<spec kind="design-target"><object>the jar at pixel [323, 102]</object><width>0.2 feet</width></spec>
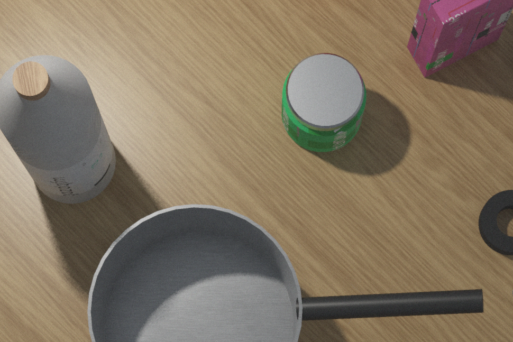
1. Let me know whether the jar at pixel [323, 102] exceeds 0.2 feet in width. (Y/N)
Y
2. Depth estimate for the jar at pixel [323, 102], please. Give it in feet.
about 5.1 feet
